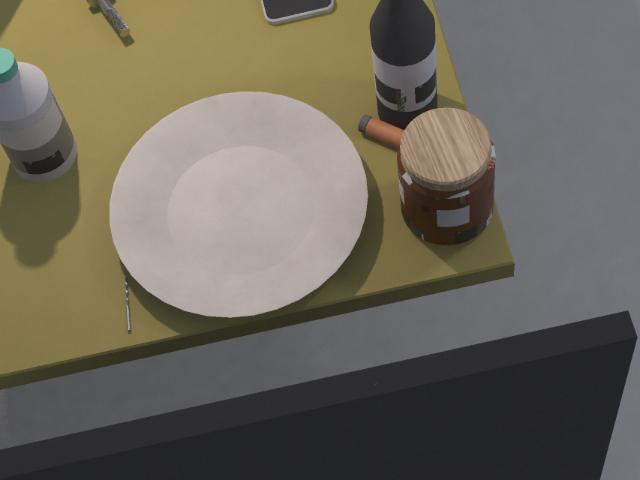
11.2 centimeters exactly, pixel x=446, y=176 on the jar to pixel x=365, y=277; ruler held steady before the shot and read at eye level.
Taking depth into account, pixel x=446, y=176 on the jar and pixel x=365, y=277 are 11.2 centimeters apart.
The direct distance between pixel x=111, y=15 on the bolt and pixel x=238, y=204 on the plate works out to 20.9 centimeters.
